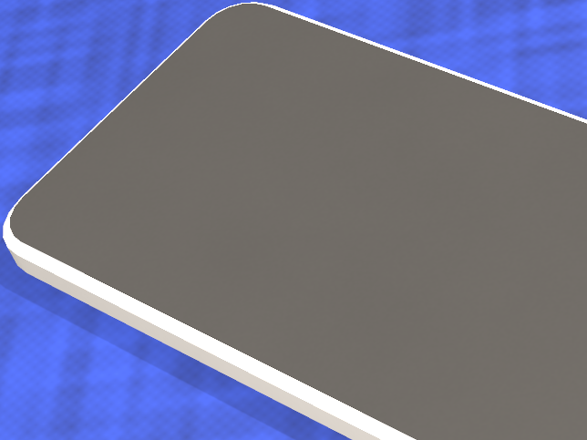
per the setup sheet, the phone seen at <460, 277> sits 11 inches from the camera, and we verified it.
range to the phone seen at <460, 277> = 11 inches
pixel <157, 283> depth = 12 inches
